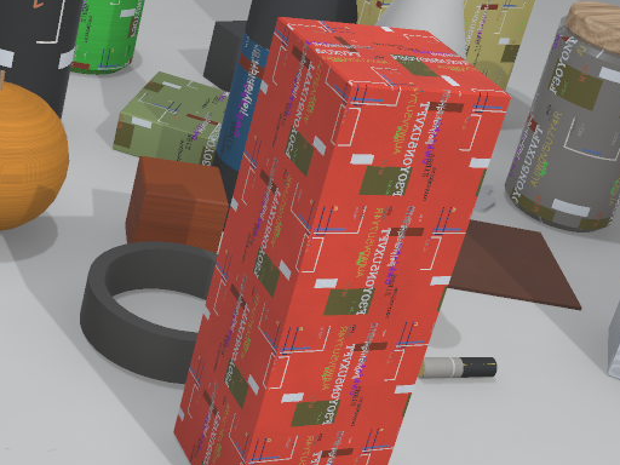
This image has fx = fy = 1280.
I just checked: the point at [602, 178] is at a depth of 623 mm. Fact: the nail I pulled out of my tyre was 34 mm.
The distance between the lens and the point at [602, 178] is 623 mm.
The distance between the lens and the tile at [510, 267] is 583 mm.
